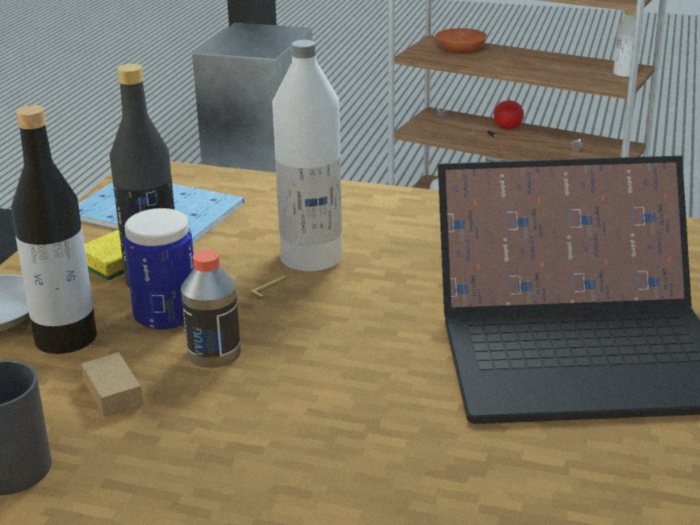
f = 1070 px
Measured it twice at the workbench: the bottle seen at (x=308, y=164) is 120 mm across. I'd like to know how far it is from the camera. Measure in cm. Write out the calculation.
Physical span: about 12.0 cm (your figure)
Opposite edges: (274, 156), (339, 154)
Apparent span = sqrt((339 - 274)^2 + (156 - 154)^2) = 65 px
Distance from the camera = focal length * physical span / apparent span = 1070 * 12.0 / 65 = 197.5 cm
